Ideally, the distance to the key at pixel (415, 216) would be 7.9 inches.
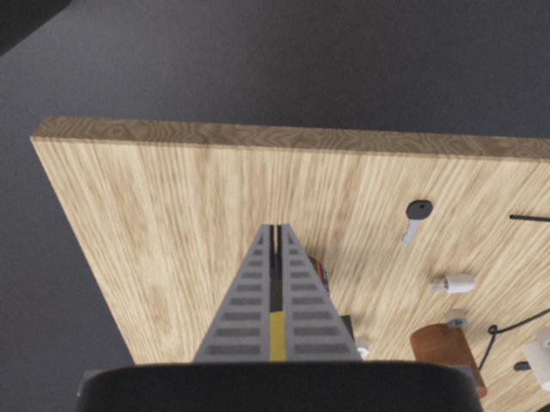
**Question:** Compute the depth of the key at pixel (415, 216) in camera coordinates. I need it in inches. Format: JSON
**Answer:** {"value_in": 11}

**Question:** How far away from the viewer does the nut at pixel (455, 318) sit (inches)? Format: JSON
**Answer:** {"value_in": 14.7}

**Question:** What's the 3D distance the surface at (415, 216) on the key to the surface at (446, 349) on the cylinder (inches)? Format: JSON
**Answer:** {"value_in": 7.3}

